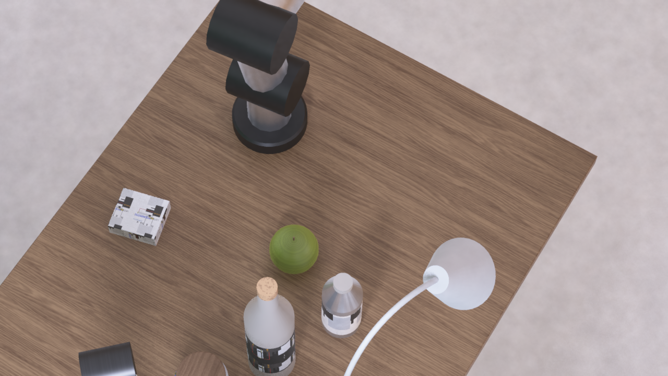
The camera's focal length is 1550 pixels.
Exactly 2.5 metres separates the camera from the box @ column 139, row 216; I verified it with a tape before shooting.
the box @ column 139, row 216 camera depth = 2.5 metres
